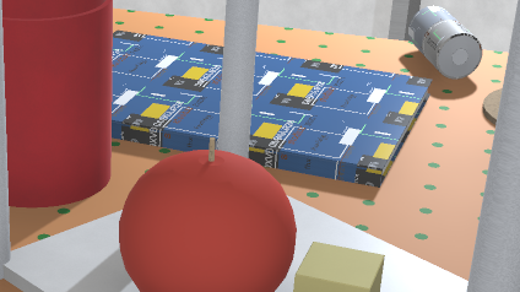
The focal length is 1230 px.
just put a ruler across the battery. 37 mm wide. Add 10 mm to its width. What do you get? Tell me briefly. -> Going by the figure you gave, it's 47 mm.
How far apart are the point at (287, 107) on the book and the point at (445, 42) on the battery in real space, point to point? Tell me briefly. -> It comes to 172 mm.
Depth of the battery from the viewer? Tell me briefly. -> The depth is 998 mm.
